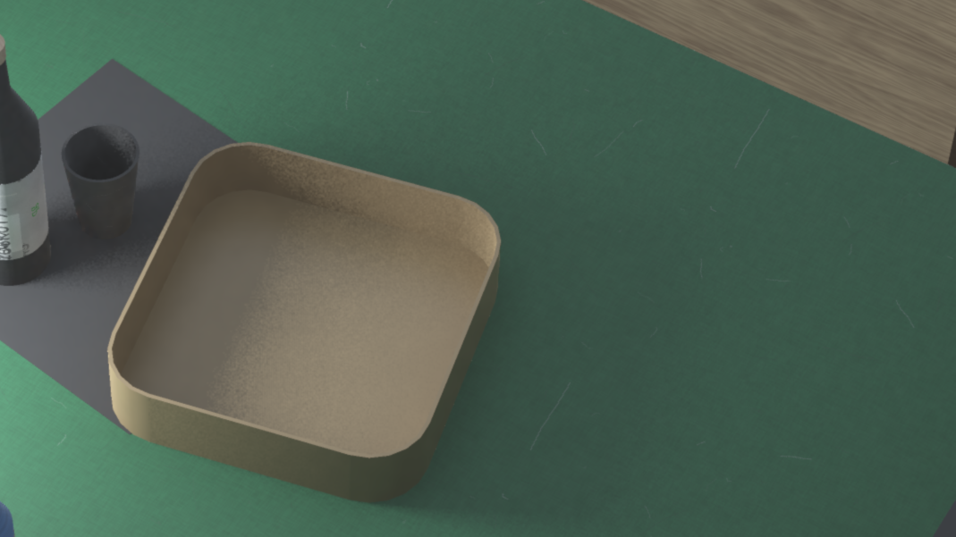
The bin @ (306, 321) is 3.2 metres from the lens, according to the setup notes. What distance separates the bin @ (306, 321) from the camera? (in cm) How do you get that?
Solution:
Depth: about 320.0 cm (given)
No estimate is needed, so the answer is 320.0 cm.
